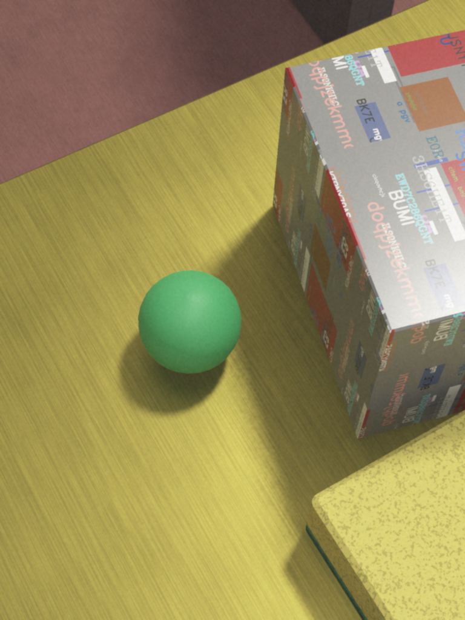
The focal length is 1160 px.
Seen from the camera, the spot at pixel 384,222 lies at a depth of 15 inches.
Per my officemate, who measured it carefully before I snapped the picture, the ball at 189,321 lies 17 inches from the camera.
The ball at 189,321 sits 17 inches from the camera.
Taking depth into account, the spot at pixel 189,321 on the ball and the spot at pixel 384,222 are 3 inches apart.
